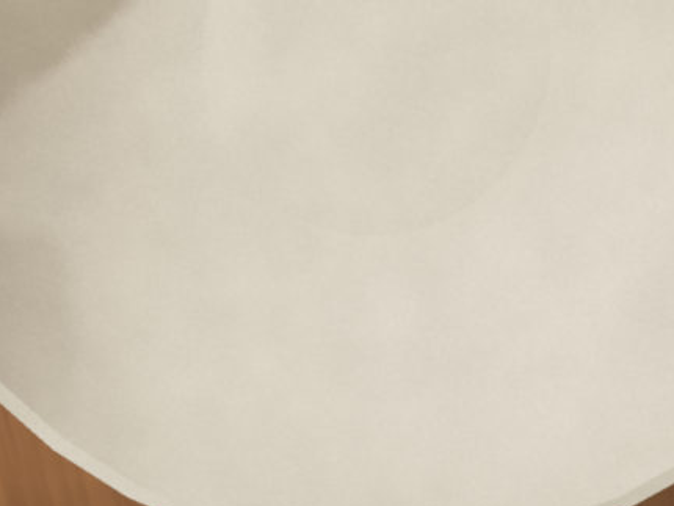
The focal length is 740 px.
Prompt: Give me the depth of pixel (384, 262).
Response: About 17.2 centimetres.

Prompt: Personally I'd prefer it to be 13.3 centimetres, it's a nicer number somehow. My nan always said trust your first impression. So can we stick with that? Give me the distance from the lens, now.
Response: The camera is 17.2 centimetres from pixel (384, 262).

